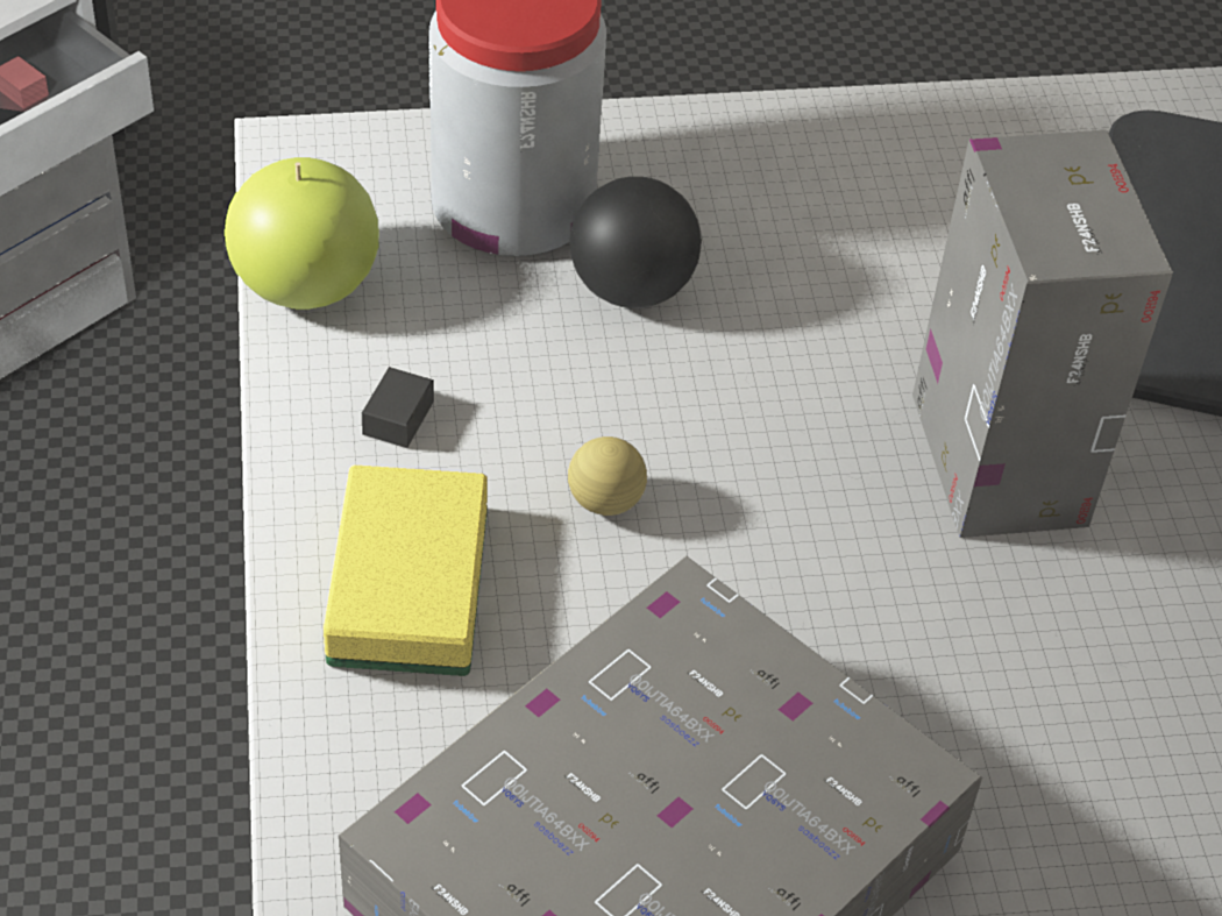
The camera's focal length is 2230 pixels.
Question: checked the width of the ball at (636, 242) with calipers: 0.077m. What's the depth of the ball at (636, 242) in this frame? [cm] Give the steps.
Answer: Real size ≈ 7.7 cm (given)
Opposite edges: (588, 288), (681, 195)
Size in the image = sqrt((681 - 588)^2 + (288 - 195)^2) = 132 px
Depth = focal length * real size / size in the image = 2230 * 7.7 / 132 = 130.1 cm
